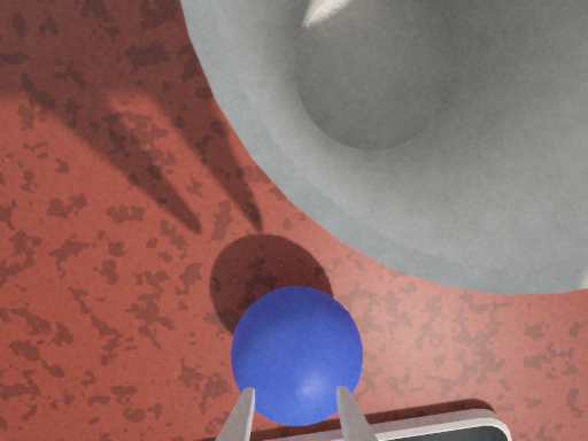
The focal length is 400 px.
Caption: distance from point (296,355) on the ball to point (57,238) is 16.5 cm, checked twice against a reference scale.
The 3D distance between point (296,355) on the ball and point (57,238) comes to 16.5 cm.
